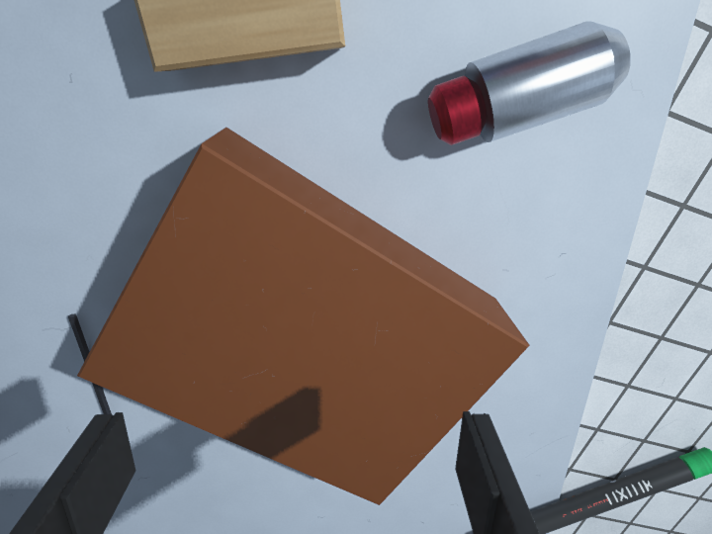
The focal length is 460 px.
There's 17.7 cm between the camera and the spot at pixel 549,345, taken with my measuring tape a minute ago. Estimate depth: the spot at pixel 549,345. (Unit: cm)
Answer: 17.7 cm.
